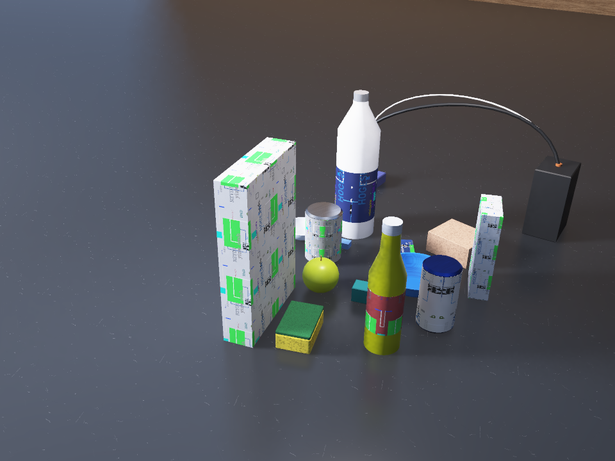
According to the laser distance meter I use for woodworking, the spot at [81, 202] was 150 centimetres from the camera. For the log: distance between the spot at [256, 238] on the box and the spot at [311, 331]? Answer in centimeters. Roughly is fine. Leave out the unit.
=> 18
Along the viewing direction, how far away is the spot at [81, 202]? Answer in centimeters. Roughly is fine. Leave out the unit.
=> 150
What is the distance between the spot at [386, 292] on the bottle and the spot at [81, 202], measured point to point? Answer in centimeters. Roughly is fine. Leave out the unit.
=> 88
